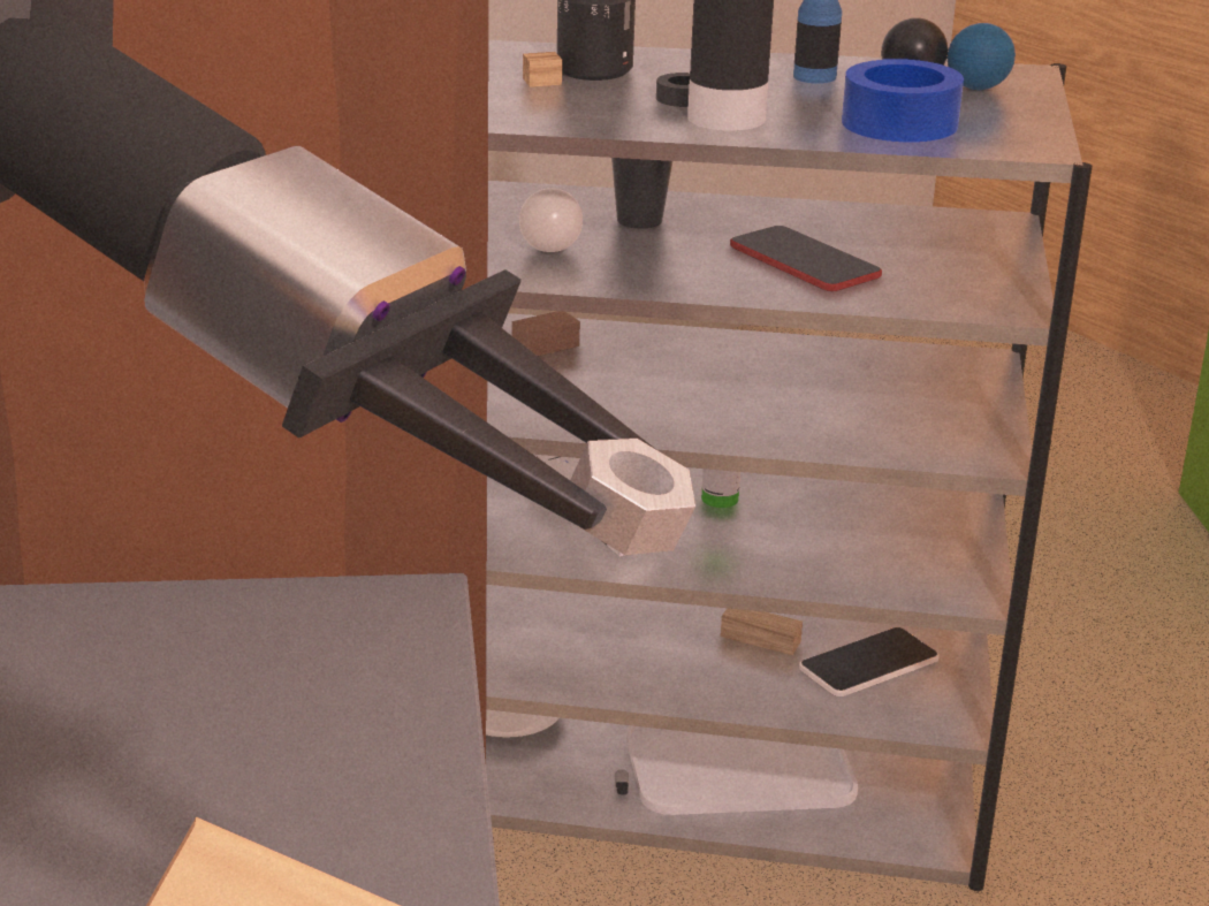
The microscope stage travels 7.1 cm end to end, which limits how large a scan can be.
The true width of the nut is 2.8 cm.
